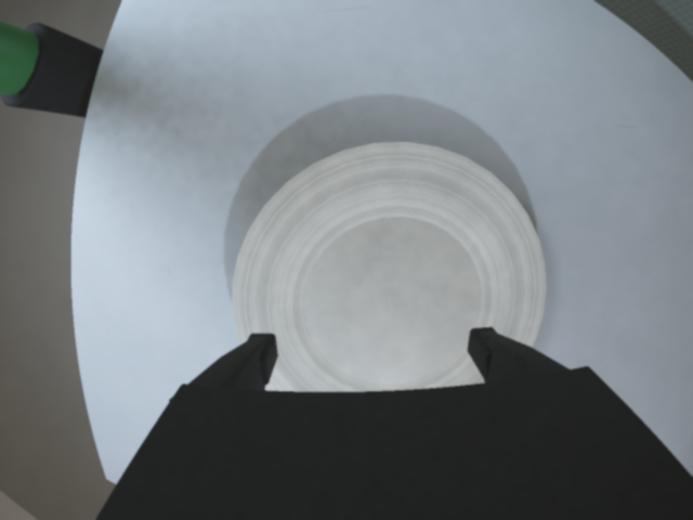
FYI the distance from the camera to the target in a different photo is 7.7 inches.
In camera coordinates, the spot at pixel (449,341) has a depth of 9.8 inches.
